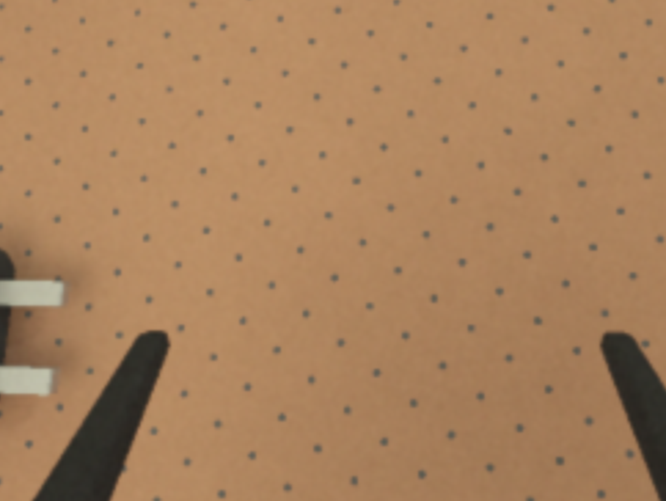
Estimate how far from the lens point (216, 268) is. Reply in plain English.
About 170 millimetres.

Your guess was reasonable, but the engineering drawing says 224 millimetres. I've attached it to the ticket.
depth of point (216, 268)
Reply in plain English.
224 millimetres from the camera.

